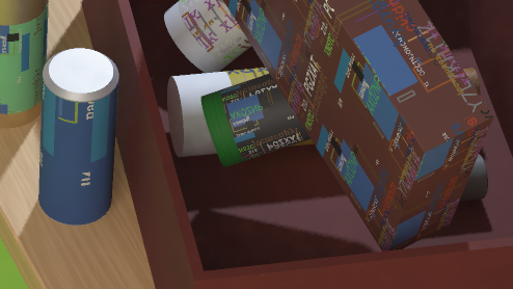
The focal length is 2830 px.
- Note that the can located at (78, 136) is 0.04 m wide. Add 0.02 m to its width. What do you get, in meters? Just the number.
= 0.06
